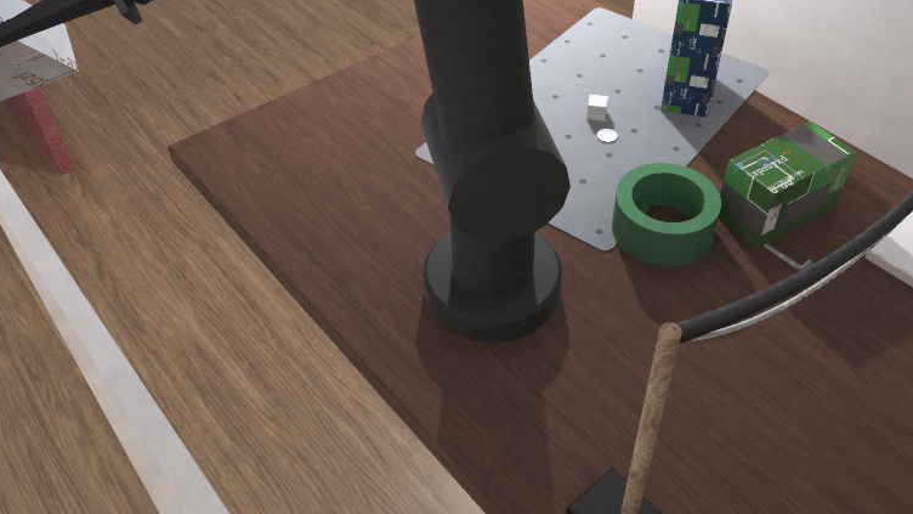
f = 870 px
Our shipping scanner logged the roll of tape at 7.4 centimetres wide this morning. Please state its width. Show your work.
Actual size = 7.4 cm (as stated)
There's nothing to calculate: the width is 7.4 cm.
